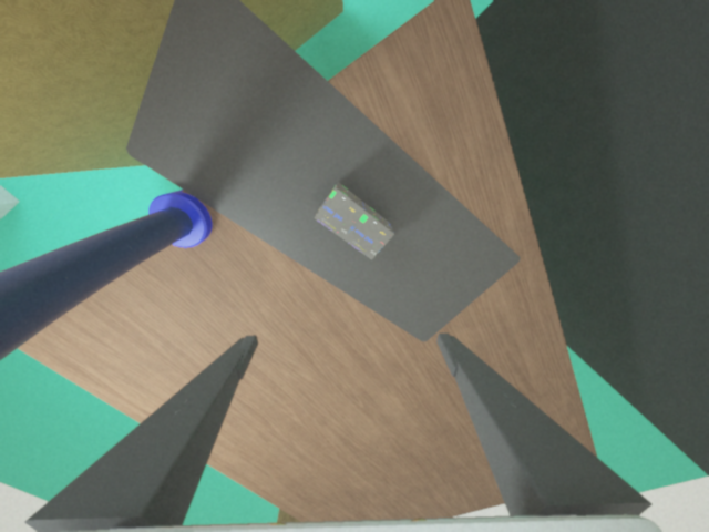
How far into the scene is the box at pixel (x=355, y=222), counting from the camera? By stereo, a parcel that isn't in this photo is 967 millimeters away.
about 355 millimeters
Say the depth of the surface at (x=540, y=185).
about 776 millimeters
